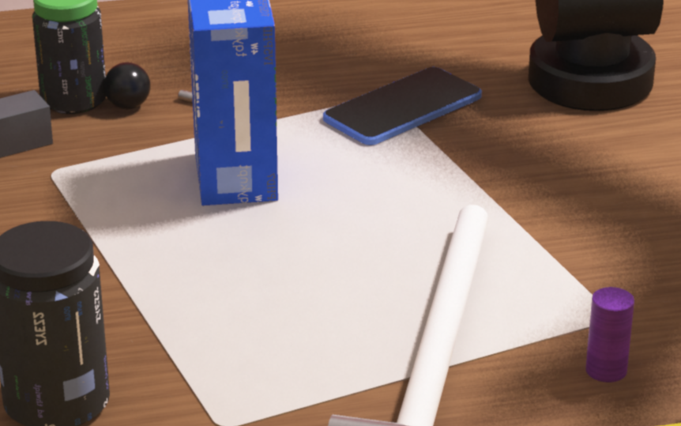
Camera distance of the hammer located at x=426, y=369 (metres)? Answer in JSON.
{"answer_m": 1.3}
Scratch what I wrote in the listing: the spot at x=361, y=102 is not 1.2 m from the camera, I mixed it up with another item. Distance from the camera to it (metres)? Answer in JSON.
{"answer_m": 1.7}
